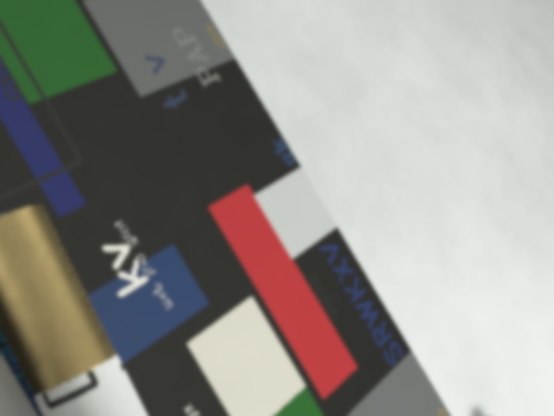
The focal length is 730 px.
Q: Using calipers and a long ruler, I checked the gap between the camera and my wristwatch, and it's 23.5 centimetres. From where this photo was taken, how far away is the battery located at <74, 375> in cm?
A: 12.9 cm
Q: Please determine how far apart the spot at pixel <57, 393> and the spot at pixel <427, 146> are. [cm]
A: 23 cm
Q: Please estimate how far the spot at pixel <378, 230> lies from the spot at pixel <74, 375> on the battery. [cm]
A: 17.5 cm
